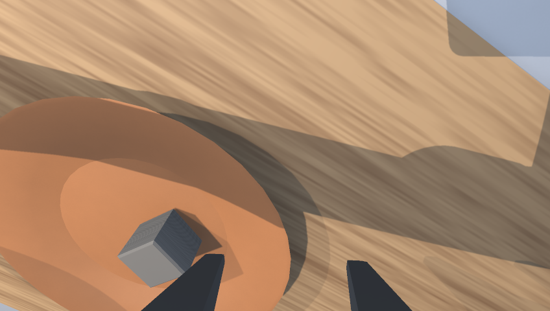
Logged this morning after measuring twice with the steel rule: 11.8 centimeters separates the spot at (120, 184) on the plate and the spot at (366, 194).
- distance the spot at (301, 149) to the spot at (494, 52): 7.7 centimeters.
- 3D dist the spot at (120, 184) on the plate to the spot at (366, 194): 11.8 centimeters.
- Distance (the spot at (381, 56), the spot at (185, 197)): 10.7 centimeters.
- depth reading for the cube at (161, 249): 13.7 centimeters.
